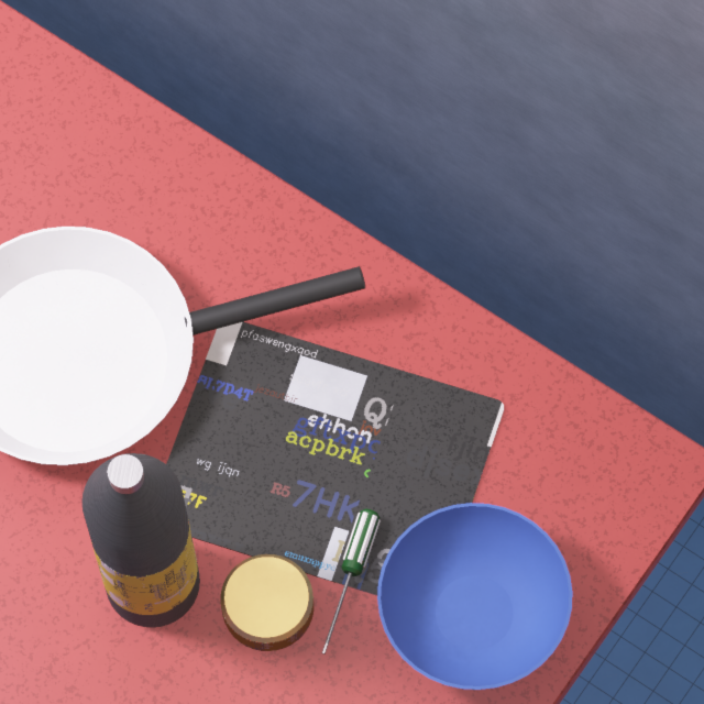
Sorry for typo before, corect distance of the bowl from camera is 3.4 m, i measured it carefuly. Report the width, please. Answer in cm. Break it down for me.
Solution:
Distance ≈ 340.0 cm, as given
Opposite edges: (377, 596), (571, 596)
Span in pixels = 571 − 377 = 194 px
Focal length ≈ 3540 px
Physical span = distance × span in pixels / focal length = 340.0 × 194 / 3540 = 18.6 cm
